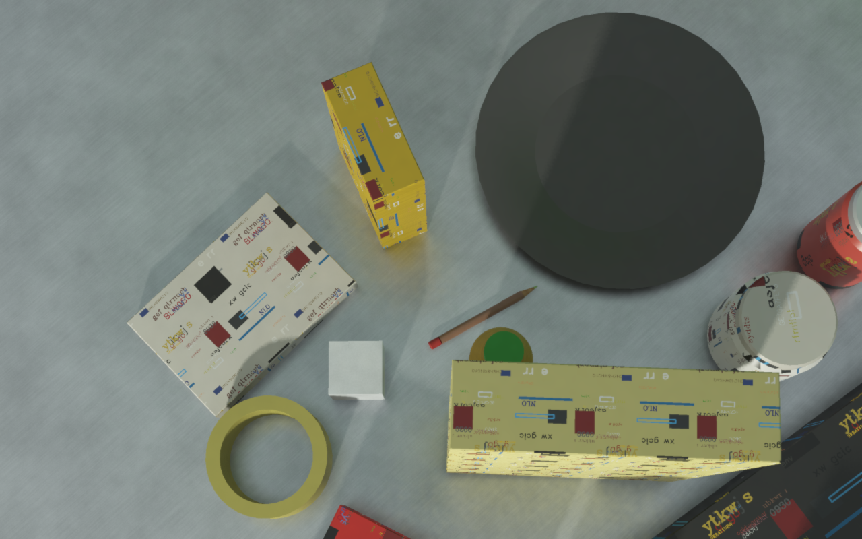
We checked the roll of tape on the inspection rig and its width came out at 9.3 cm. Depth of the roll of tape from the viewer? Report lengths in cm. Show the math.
Actual size = 9.3 cm (from the question)
Opposite edges: (205, 457), (332, 457)
Size in the image = 332 - 205 = 127 px
Focal length ≈ 1180 px
Distance from the camera = focal length * actual size / size in the image = 1180 * 9.3 / 127 = 86.4 cm
